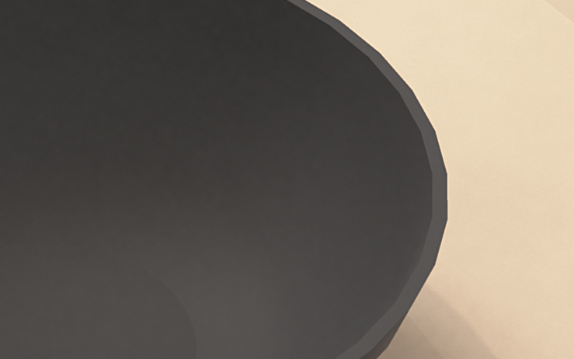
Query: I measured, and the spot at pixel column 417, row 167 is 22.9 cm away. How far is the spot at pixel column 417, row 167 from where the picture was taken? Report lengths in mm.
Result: 229 mm
